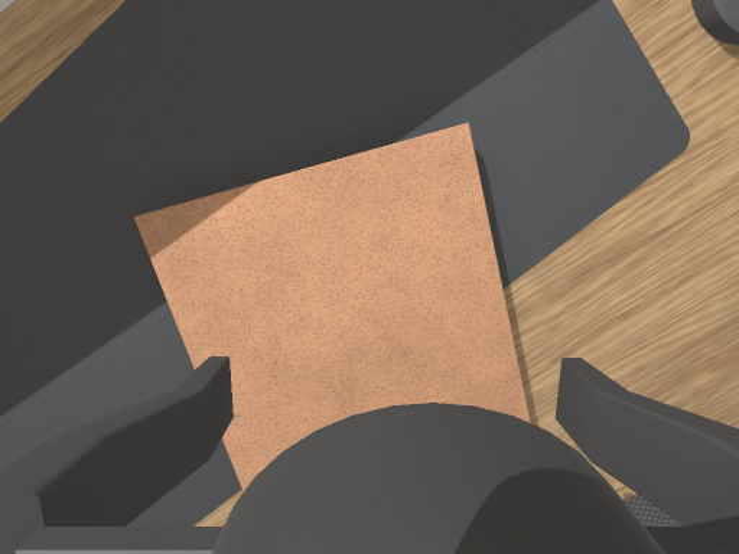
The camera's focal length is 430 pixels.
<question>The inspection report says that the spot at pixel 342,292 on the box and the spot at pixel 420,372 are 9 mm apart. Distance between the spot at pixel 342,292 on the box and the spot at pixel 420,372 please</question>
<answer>9 mm can't be right. It looks like about 9 cm.</answer>
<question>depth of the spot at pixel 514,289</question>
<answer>36.1 cm.</answer>
